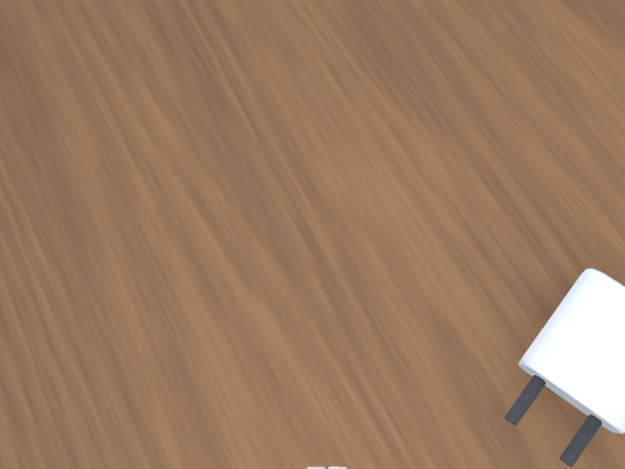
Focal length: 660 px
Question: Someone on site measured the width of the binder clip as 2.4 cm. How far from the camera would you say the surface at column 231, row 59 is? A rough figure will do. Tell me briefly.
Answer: Somewhere near 26 cm.

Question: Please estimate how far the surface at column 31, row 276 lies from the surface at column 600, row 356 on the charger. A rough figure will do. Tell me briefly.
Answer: roughly 20 cm

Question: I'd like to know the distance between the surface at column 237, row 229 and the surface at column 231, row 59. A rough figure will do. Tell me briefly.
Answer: approx 7 cm

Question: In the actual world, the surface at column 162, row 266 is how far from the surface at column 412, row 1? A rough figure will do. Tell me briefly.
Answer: Looks like 14 cm.

